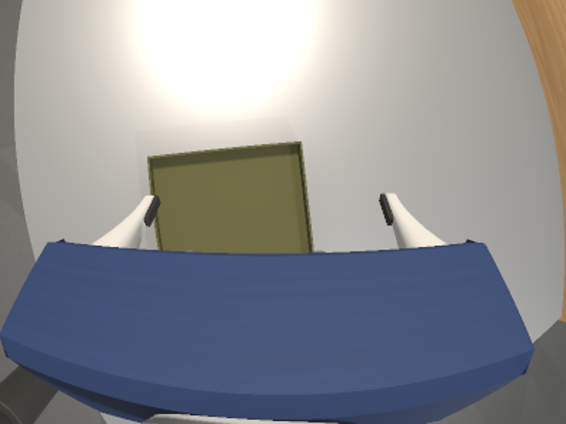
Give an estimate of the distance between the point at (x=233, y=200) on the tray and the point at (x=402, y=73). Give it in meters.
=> 0.28
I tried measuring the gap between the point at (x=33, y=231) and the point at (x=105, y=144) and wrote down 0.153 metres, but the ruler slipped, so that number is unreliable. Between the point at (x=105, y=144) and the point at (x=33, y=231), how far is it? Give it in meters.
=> 0.15
